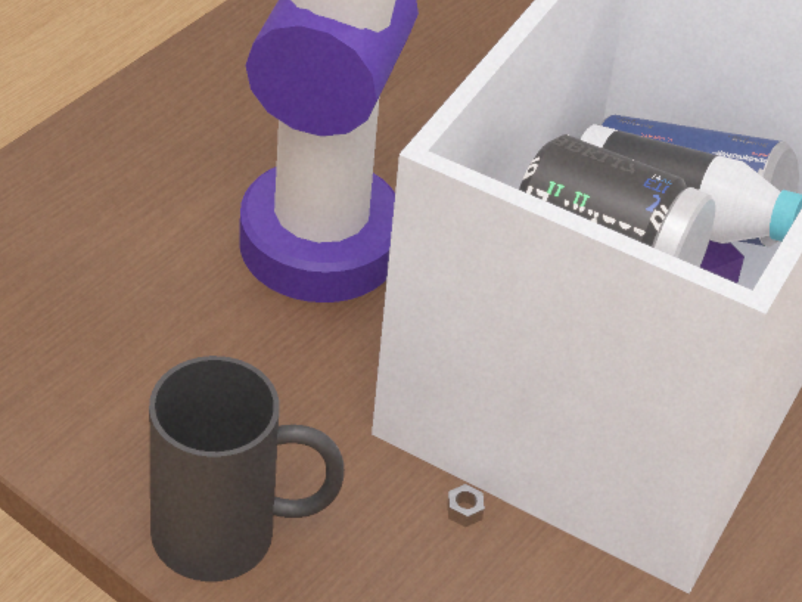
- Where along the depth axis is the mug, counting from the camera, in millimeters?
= 999
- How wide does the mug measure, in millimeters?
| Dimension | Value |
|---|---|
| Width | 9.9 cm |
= 99
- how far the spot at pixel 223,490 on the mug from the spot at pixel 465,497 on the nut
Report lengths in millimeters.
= 164
